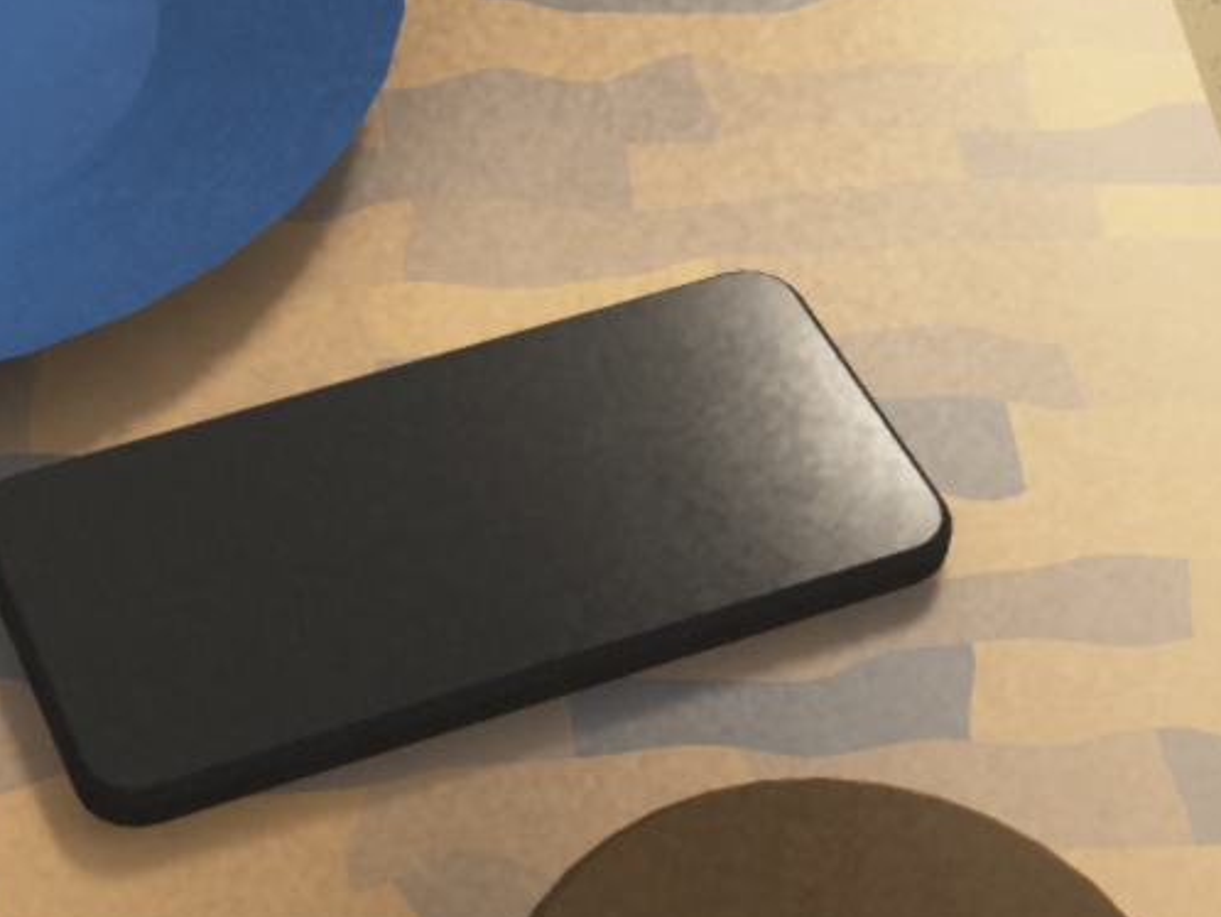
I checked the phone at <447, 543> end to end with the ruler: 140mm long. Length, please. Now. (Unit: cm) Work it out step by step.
Physical span ≈ 14.0 cm, as given
So the length is 14.0 cm.
